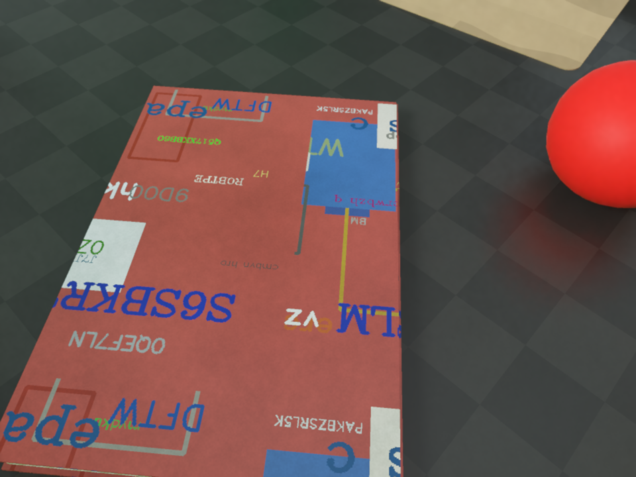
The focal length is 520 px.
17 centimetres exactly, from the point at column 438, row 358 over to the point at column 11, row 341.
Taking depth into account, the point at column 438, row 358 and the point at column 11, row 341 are 17 centimetres apart.
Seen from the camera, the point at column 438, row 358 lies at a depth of 20.5 centimetres.
